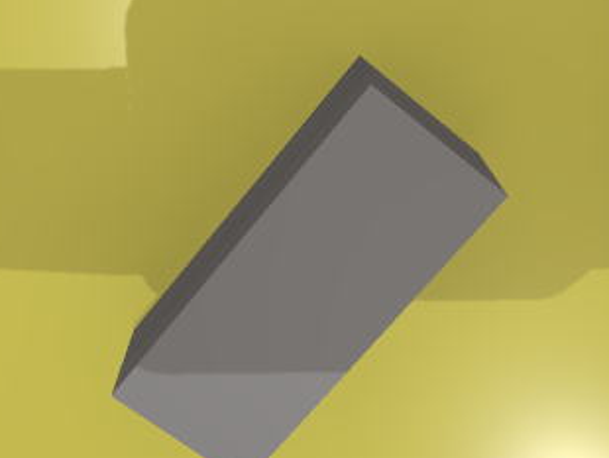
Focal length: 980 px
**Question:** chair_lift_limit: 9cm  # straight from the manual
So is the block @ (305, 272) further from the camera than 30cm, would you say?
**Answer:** no

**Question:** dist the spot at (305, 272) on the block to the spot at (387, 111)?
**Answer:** 3cm

